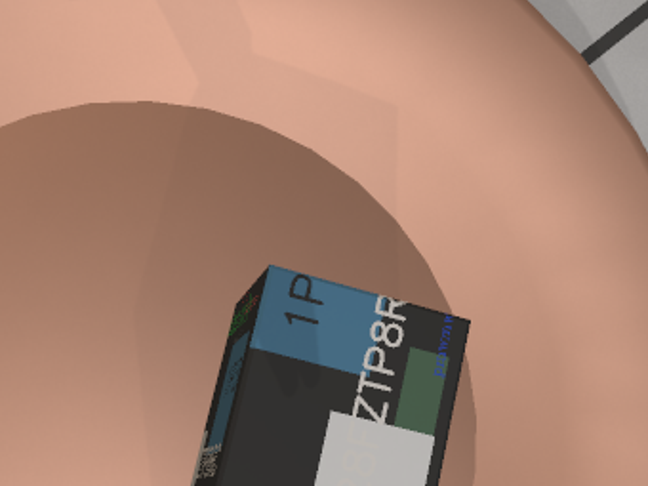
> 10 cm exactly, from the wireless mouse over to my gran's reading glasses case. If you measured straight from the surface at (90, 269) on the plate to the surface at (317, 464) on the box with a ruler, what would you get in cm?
7.3
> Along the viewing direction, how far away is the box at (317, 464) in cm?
18.2
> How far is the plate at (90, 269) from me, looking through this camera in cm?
22.5
